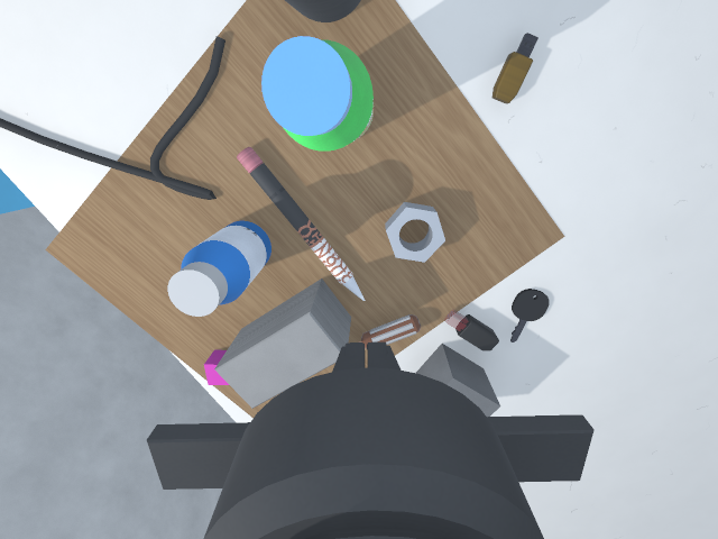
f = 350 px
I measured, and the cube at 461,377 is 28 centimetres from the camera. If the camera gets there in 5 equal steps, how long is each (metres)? 0.056 m.
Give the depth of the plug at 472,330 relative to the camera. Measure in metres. Approx. 0.292 m.
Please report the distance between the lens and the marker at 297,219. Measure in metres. Approx. 0.265 m.
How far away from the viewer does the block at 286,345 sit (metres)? Approx. 0.25 m.
